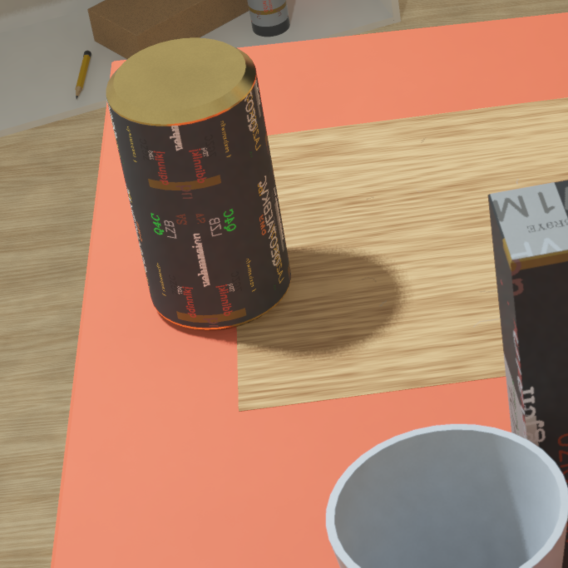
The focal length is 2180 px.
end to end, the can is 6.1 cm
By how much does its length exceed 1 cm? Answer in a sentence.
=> That comes to 5.1 cm.
